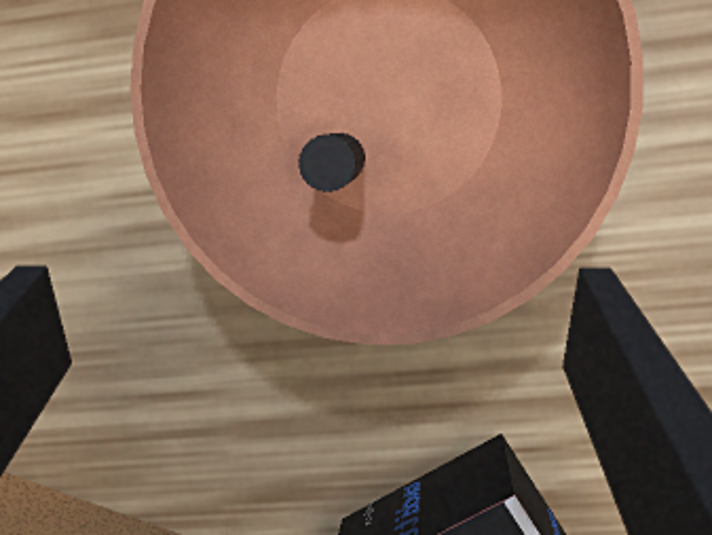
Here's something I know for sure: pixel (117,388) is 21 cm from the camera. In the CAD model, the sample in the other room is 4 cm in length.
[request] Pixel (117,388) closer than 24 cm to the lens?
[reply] Yes
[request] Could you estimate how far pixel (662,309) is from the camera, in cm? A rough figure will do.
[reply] About 18 cm
